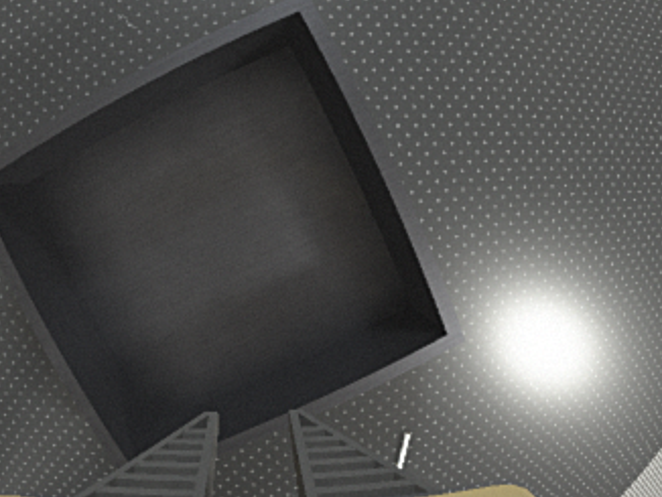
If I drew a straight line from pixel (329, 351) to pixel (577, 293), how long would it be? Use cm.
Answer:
Looks like 19.2 cm.
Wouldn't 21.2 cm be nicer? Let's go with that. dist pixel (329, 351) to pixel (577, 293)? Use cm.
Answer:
Just about 19.2 cm.
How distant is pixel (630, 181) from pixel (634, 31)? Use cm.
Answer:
I get 12.1 cm.
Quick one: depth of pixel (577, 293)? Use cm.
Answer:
Approximately 33.6 cm.
